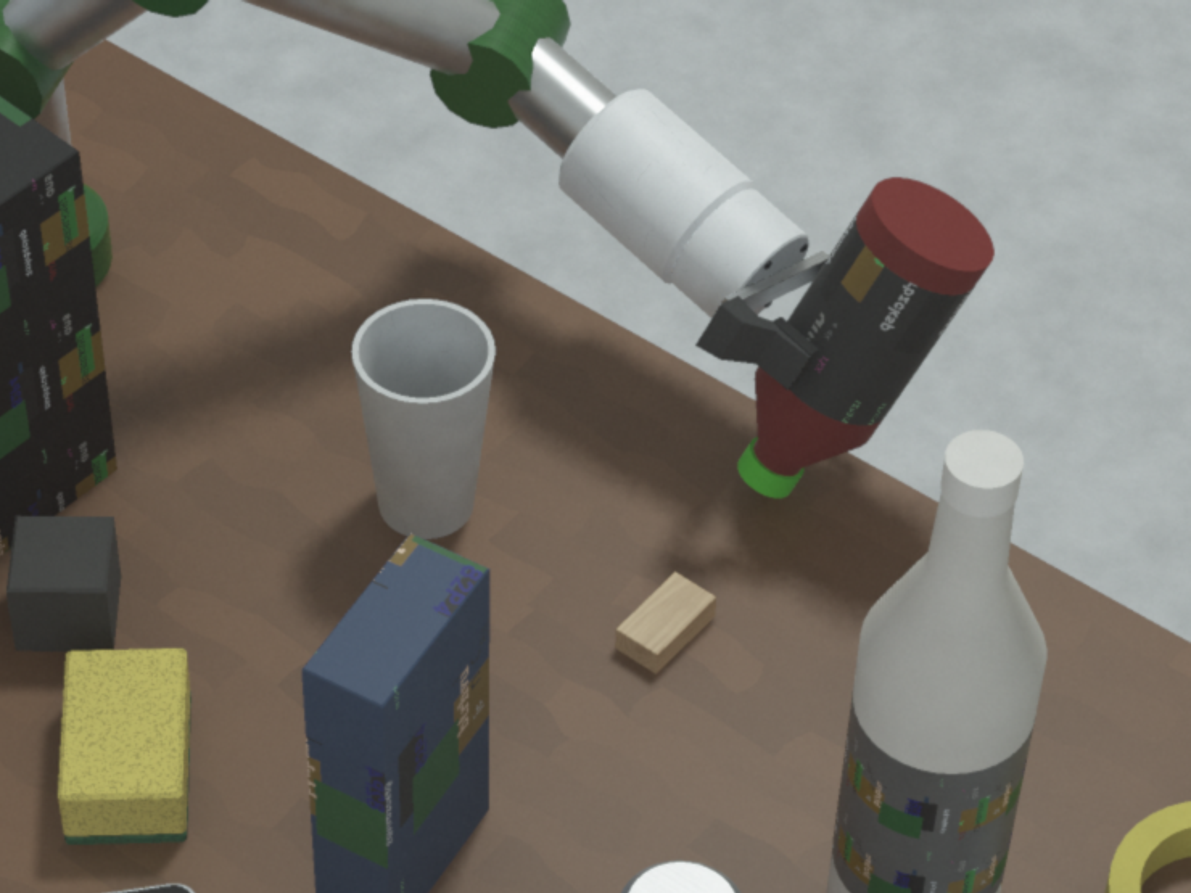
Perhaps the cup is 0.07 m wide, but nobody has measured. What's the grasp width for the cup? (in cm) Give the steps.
Distance ≈ 165.4 cm
Edge pixels: (363, 410), (483, 426)
Span in the image = √((483 − 363)² + (426 − 410)²) = 121 px
Focal length ≈ 3500 px
Actual span = distance × span in the image ÷ focal length = 165.4 × 121 ÷ 3500 = 5.7 cm
